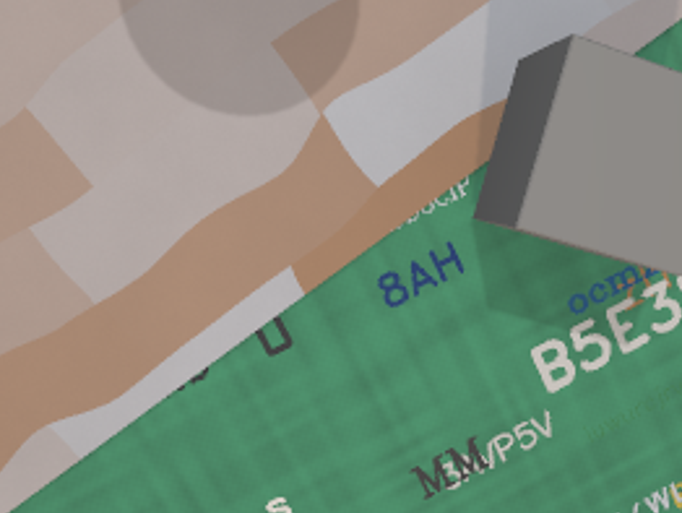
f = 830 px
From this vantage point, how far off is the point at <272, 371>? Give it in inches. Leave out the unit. 9
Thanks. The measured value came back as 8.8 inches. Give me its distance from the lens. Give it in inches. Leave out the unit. 8.8
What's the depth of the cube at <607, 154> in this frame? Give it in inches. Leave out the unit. 7.1
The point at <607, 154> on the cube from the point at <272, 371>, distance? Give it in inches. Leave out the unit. 4.1
